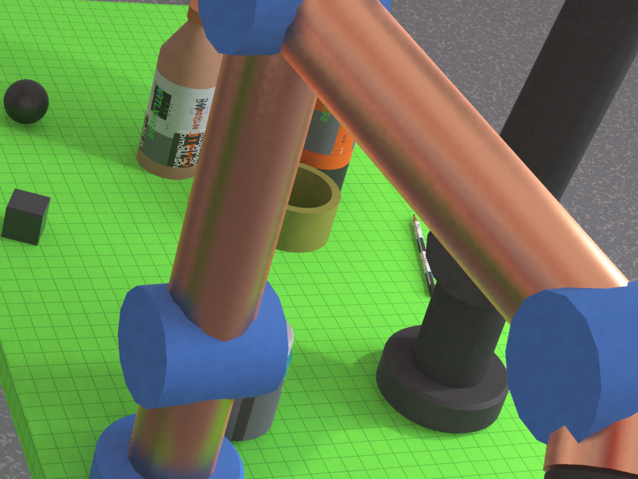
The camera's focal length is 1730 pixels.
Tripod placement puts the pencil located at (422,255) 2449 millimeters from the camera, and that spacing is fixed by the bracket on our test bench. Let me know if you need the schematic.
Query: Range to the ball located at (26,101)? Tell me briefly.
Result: 2448 millimeters from the camera.
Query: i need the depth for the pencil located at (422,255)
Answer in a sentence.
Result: It's 2449 millimeters, as stated.
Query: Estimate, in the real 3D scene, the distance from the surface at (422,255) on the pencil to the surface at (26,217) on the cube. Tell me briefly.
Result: 571 millimeters
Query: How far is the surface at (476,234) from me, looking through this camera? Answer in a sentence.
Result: The camera is 1432 millimeters from the surface at (476,234).
